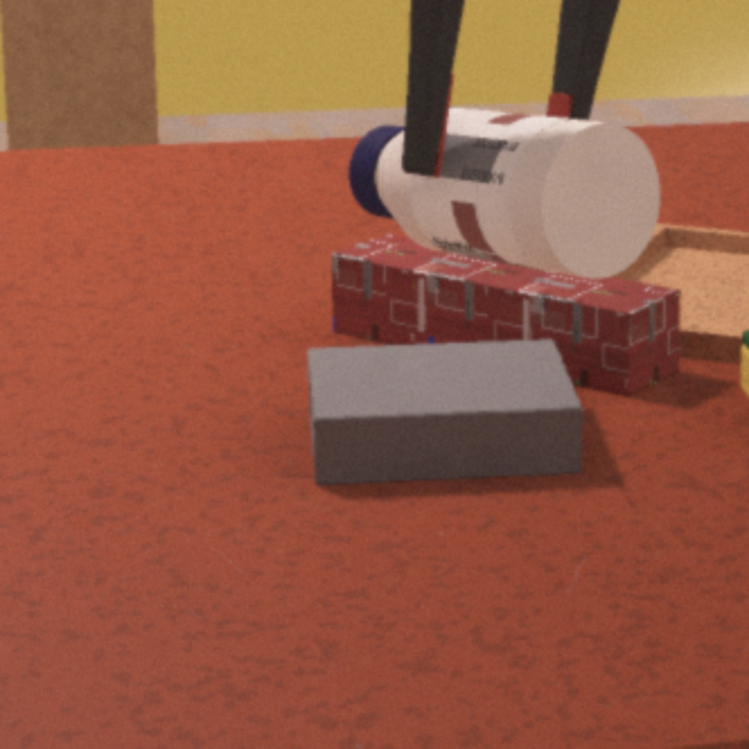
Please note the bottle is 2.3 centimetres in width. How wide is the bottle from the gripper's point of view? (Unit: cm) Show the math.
Actual size = 2.3 cm (given)
Answer: 2.3 cm
